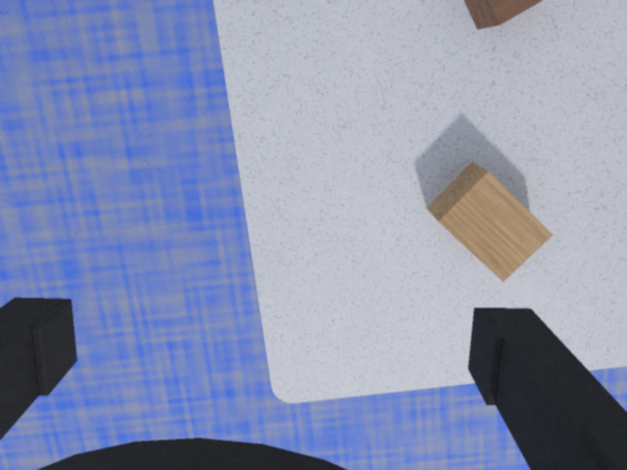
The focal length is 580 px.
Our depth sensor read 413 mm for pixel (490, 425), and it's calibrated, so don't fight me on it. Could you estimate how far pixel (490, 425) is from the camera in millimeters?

413 mm

